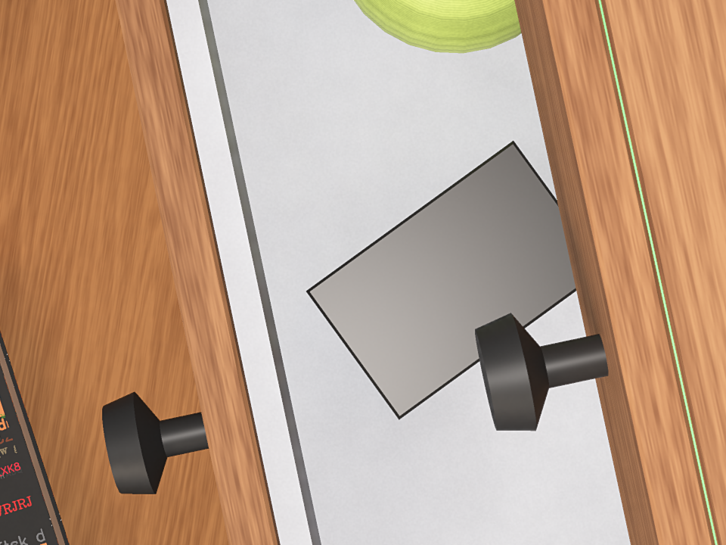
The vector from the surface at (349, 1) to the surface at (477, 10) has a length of 6.5 cm.
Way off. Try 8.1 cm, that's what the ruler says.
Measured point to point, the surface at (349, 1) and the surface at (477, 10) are 8.1 cm apart.
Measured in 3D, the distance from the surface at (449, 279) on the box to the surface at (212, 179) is 8.9 cm.
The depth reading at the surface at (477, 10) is 74 cm.
